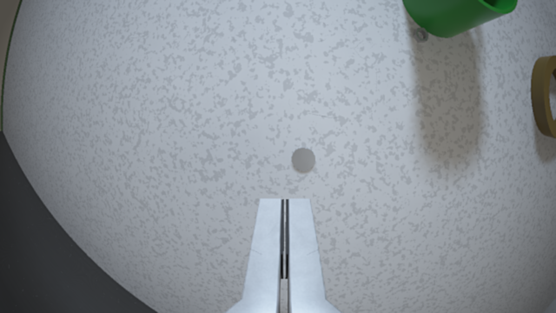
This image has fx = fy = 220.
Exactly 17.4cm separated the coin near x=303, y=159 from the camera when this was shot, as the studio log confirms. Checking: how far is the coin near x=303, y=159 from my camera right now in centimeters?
17.4cm
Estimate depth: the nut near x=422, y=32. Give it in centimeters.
13.3cm
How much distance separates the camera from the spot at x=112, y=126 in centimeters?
20.1cm
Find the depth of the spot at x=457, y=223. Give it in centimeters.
16.5cm
